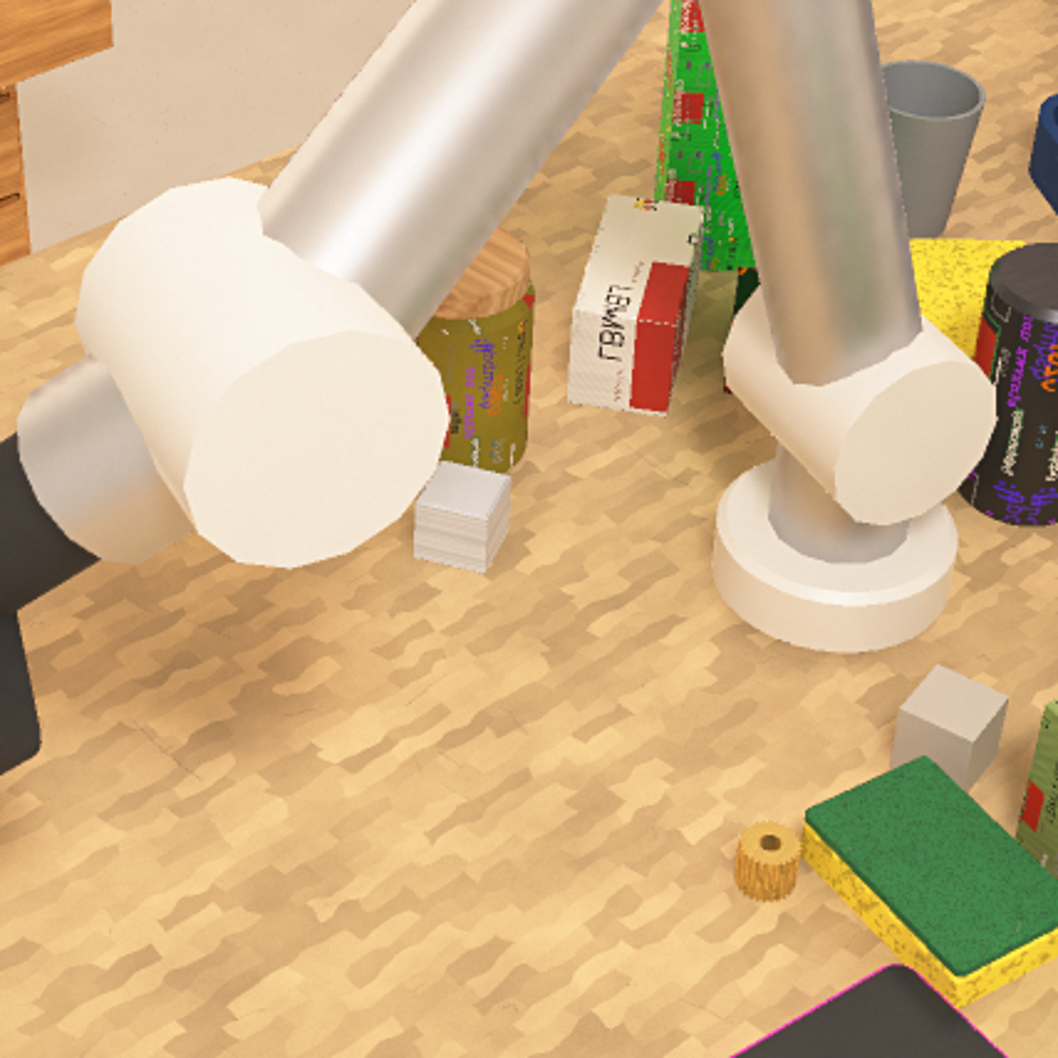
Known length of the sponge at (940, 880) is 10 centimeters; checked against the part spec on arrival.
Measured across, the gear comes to 2.3 centimeters.
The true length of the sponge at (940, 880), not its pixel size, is 10 centimeters.
